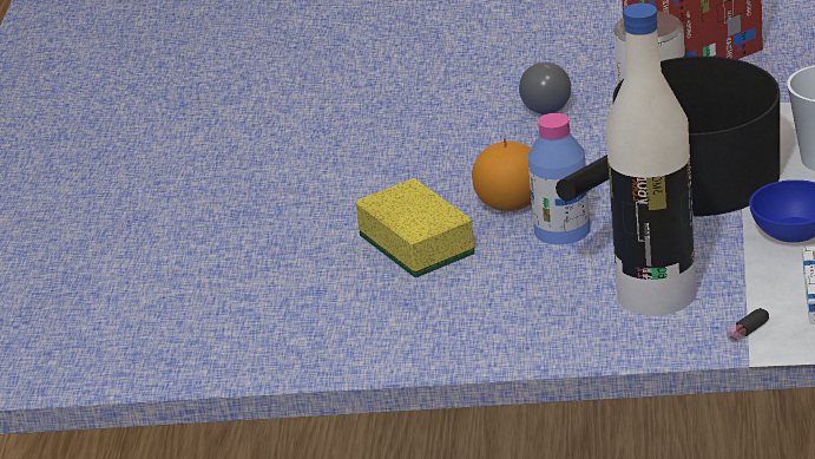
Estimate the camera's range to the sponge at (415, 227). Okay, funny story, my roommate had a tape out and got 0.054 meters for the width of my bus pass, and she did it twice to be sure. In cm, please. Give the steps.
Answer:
Physical size ≈ 8.0 cm
Opposite edges: (391, 258), (438, 196)
Size in the image = √((438 − 391)² + (258 − 196)²) = 78 px
Focal length ≈ 2540 px
Depth = focal length × physical size ÷ size in the image = 2540 × 8.0 ÷ 78 = 260.5 cm
